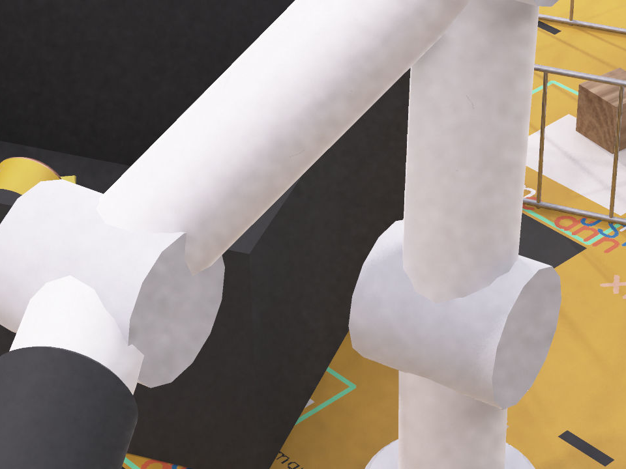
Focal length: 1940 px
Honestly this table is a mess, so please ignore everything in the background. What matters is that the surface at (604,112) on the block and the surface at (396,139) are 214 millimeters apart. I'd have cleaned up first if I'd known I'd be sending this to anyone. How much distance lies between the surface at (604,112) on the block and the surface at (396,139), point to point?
I get 214 millimeters.
